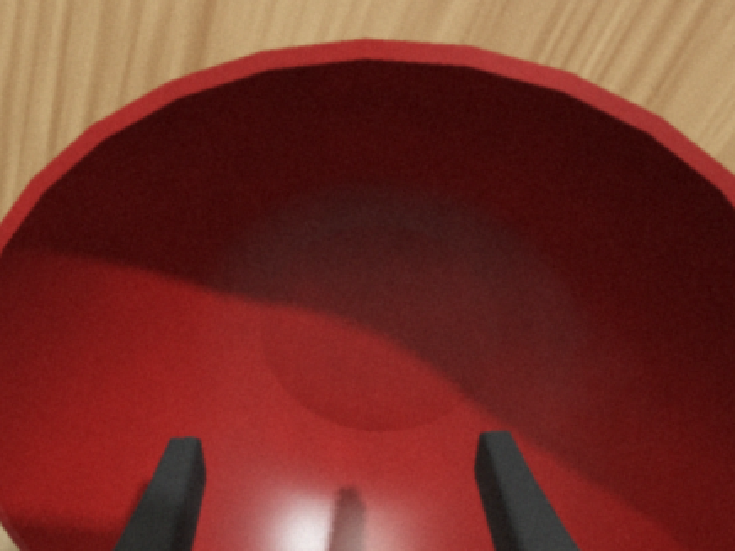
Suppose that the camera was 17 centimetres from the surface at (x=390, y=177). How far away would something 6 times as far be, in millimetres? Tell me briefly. That would be 1020 mm.
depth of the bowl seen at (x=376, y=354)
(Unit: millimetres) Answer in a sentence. Relative to the camera, the bowl seen at (x=376, y=354) sits at a depth of 201 mm.
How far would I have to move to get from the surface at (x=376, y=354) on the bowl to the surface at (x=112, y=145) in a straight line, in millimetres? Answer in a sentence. A string stretched from the surface at (x=376, y=354) on the bowl to the surface at (x=112, y=145) would measure 113 mm.
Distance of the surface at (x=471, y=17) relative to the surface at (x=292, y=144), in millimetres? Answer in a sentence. As the crow flies, the surface at (x=292, y=144) to the surface at (x=471, y=17) is 58 mm.
